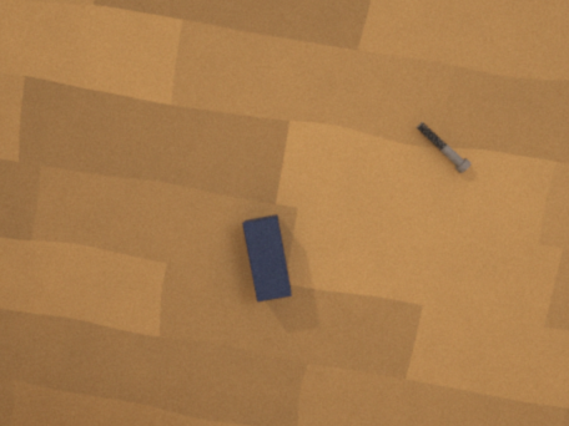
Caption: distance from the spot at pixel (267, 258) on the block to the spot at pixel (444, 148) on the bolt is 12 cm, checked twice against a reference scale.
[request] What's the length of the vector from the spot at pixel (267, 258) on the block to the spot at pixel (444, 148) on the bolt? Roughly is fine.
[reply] 12 cm
